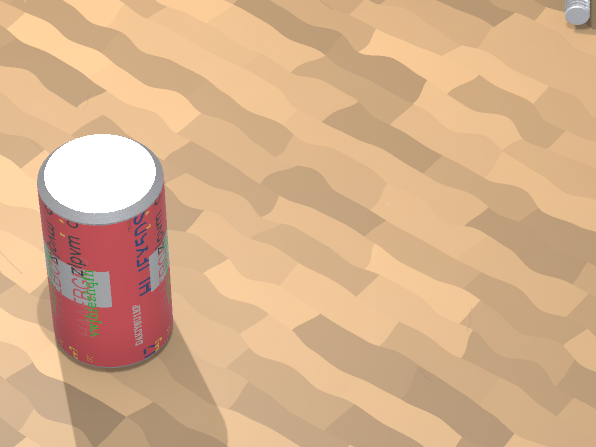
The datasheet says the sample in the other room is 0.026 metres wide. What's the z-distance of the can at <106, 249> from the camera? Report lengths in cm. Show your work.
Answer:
Real size ≈ 6.5 cm
Opposite edges: (45, 256), (167, 246)
Size in pixels = √((167 - 45)² + (256 - 246)²) = 122 px
Focal length ≈ 2600 px
Distance = focal length × real size / size in pixels = 2600 × 6.5 / 122 = 138.5 cm
